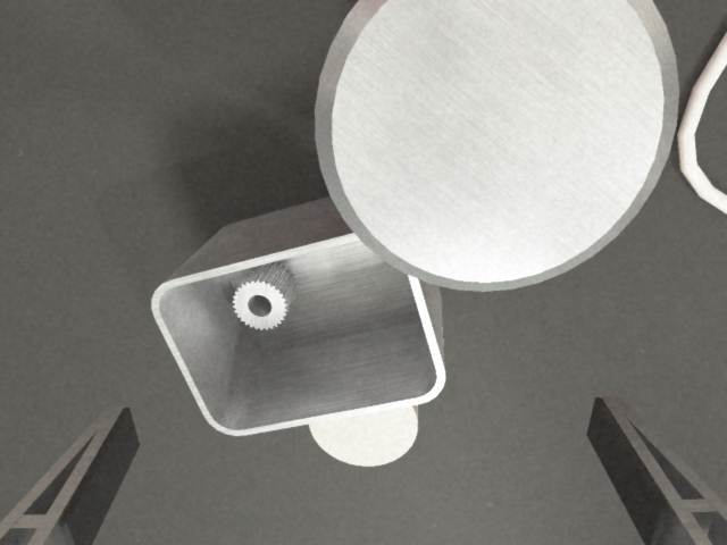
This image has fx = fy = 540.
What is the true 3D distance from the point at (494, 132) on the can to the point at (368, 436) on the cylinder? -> 189 mm.
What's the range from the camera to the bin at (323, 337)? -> 257 mm.
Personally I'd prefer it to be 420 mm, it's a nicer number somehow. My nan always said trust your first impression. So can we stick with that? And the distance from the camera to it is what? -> 257 mm.
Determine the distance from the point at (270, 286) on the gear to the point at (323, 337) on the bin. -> 46 mm.
